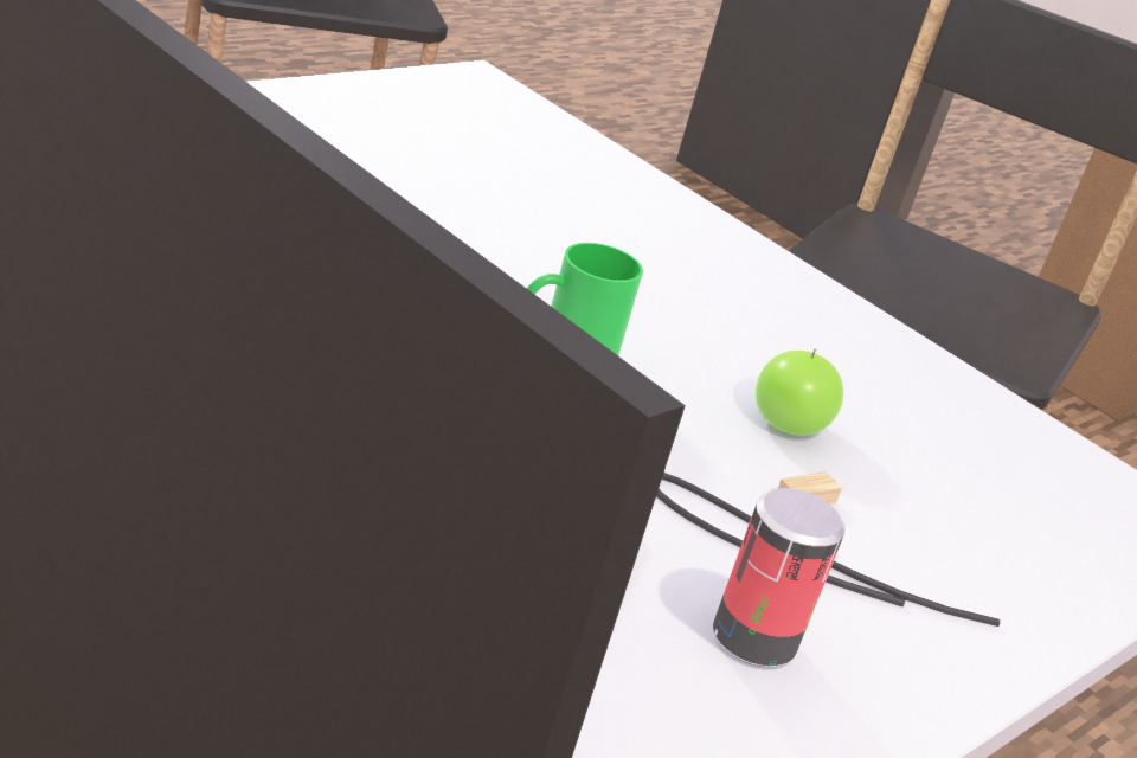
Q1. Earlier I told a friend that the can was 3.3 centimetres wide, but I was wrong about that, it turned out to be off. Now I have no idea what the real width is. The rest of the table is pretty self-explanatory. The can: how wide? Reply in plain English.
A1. I'd say 6.4 centimetres.

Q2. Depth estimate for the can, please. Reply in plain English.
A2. Around 111 centimetres.

